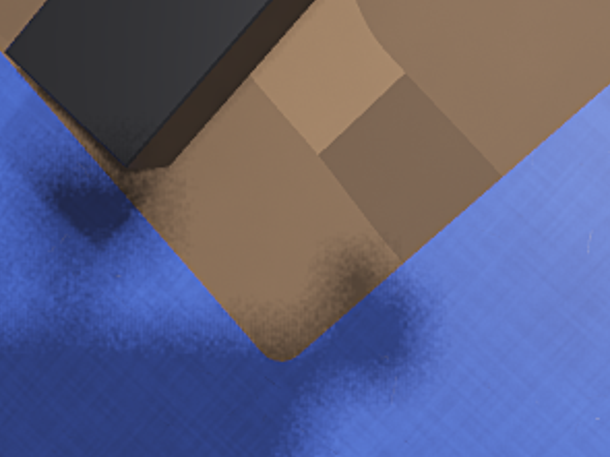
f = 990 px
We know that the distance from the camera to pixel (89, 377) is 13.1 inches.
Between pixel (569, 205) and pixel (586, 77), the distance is 1.5 inches.
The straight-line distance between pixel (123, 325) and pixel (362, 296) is 3.2 inches.
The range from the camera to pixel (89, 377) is 13.1 inches.
